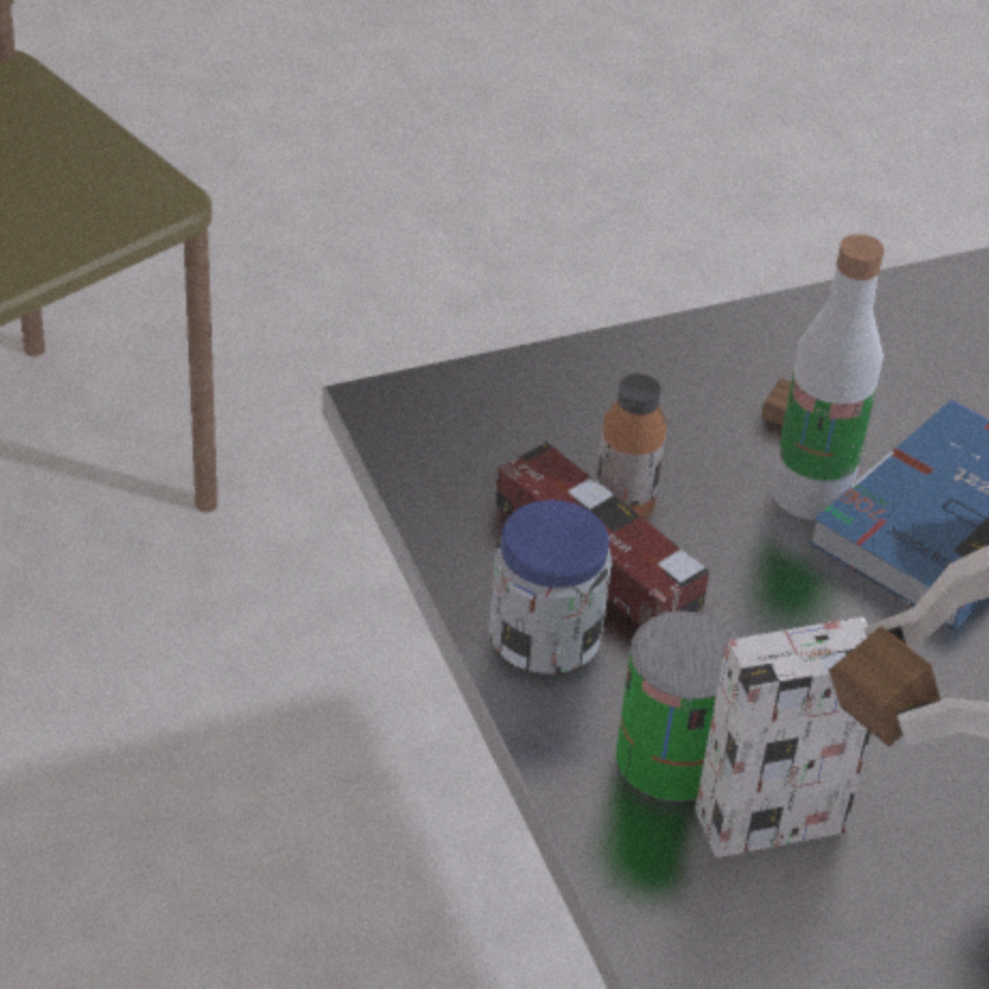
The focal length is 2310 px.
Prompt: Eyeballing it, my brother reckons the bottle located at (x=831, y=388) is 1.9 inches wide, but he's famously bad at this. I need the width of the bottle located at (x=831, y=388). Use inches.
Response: approximately 2.2 inches

